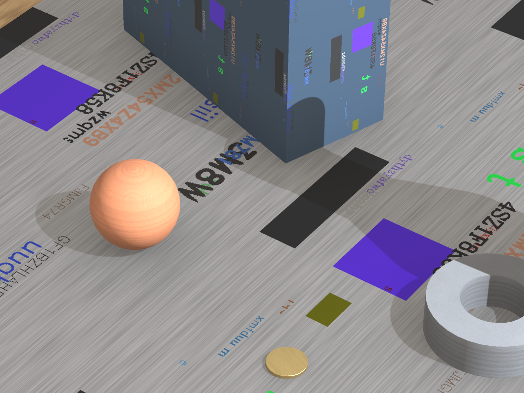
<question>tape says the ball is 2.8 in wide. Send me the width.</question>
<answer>2.8 in.</answer>
